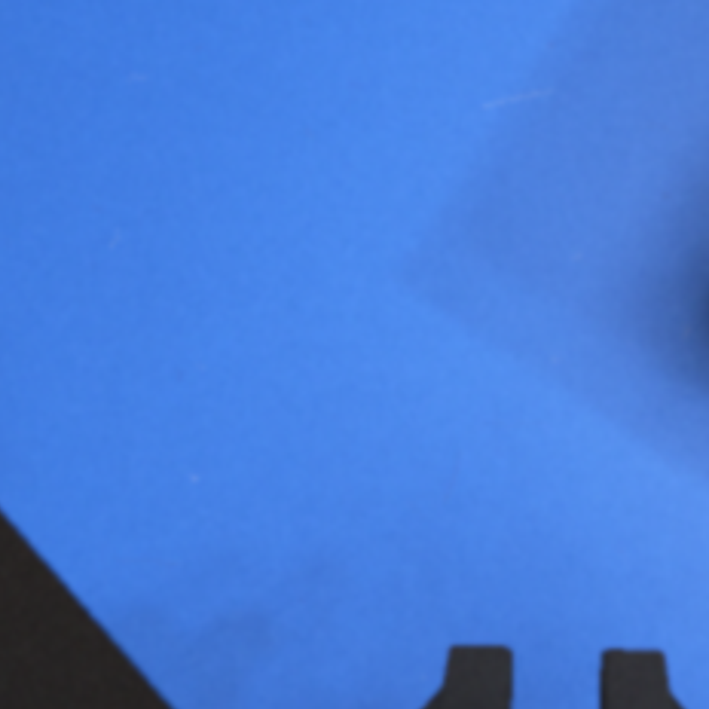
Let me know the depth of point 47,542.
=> ~232 millimetres.
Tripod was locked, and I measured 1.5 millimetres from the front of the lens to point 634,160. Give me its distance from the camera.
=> That 1.5 millimetres doesn't fit this picture. I'd estimate 193 millimetres.
